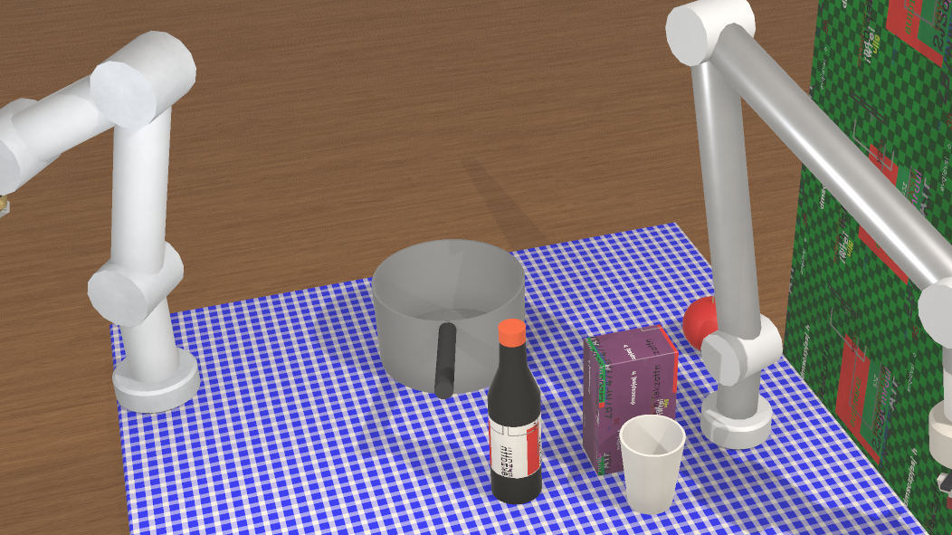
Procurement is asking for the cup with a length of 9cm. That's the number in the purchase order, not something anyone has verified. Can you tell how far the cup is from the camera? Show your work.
True span ~ 11.2 cm
Endpoints: (652, 415), (652, 513)
Apparent span = 513 - 415 = 98 px
Focal length ~ 1340 px
Distance from the camera = focal length * true span / apparent span = 1340 * 11.2 / 98 = 153.1 cm
